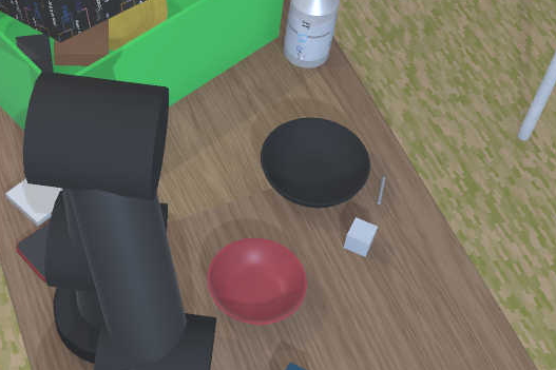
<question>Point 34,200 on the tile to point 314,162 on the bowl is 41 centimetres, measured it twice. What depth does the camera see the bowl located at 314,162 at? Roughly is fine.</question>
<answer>That's 149 centimetres.</answer>
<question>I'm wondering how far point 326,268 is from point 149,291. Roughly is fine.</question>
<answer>39 centimetres</answer>
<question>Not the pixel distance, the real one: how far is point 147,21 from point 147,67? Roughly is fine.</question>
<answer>17 centimetres</answer>
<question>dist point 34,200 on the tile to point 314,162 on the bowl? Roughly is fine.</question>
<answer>Straight line: 41 centimetres.</answer>
